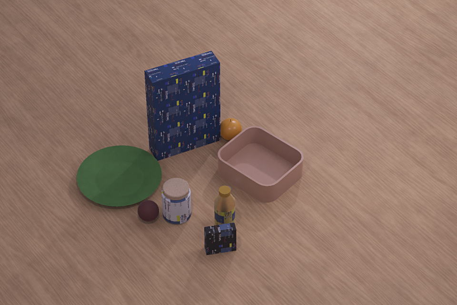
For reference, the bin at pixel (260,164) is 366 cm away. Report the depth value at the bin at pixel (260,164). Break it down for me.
Depth = 366.0 cm, as given
Answer: 366.0 cm
